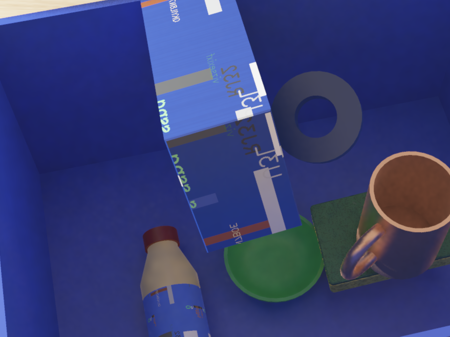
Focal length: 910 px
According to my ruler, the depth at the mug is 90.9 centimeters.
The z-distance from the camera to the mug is 90.9 centimeters.
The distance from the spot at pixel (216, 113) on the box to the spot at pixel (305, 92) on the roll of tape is 18.1 centimeters.
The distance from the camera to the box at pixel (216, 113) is 68 centimeters.
